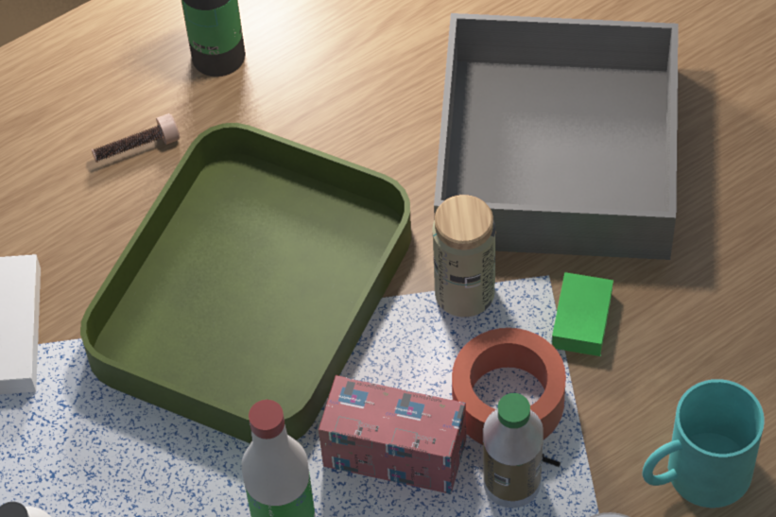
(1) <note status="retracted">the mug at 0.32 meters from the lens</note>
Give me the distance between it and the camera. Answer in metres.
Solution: 2.11 meters.
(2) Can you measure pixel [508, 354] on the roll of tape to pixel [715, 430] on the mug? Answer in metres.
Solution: 0.22 meters.
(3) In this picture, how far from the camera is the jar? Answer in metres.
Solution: 2.09 meters.
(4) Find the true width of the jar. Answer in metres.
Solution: 0.06 meters.
